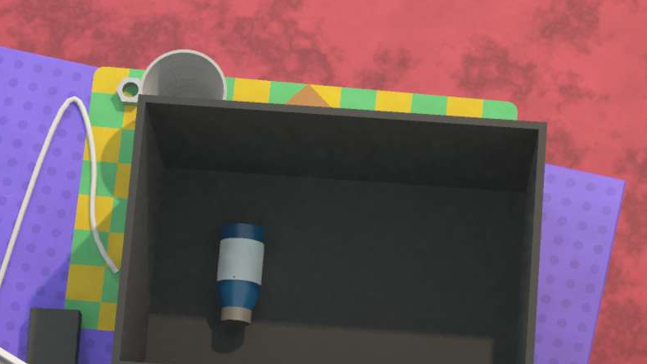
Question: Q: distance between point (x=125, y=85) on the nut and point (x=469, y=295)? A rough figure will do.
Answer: 0.4 metres.

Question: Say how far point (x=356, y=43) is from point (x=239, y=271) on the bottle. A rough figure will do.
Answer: 0.8 metres.

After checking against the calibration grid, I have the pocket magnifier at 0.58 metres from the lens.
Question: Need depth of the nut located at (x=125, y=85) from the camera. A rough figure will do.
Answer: 2.6 metres.

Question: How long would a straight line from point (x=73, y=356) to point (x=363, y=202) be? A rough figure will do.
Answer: 0.3 metres.

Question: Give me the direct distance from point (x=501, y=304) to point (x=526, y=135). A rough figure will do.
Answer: 0.2 metres.

